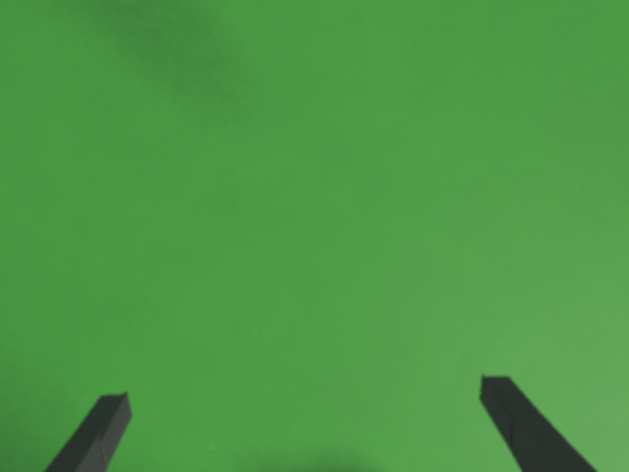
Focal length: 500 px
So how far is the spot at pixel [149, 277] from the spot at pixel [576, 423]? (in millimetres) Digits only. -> 188
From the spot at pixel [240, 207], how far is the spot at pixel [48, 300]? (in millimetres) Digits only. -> 84
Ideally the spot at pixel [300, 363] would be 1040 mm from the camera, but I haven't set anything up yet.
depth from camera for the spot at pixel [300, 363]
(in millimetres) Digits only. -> 198
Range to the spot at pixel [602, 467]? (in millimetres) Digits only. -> 215
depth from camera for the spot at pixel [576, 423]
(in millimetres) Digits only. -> 209
